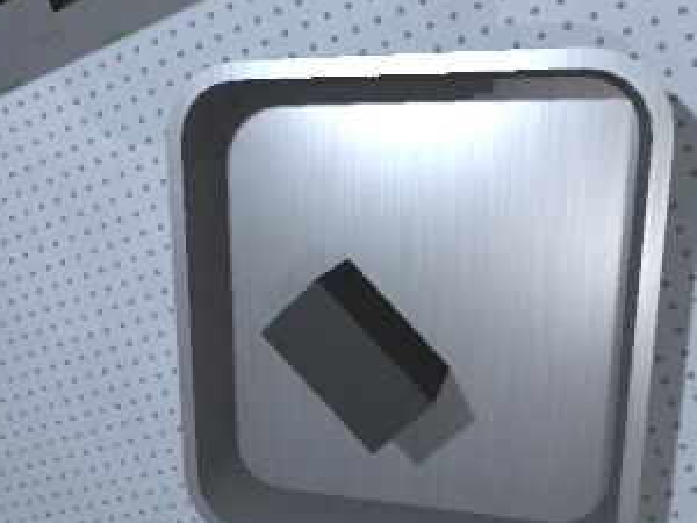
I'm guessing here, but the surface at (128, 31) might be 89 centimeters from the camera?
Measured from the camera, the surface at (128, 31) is 114 centimeters away.
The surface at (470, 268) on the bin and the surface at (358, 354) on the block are 8 centimeters apart.
